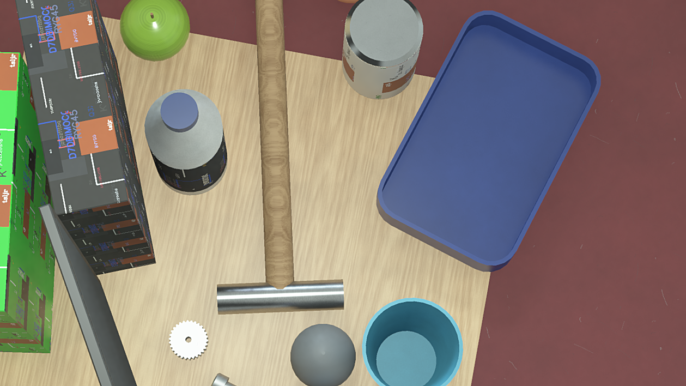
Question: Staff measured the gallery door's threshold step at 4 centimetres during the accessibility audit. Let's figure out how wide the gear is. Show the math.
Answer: Distance ~ 172.8 cm
Endpoints: (169, 343), (207, 337)
Span in the image = sqrt((207 - 169)**2 + (343 - 337)**2) = 38 px
Focal length ~ 1980 px
Actual span = distance * span in the image / focal length = 172.8 * 38 / 1980 = 3.3 cm
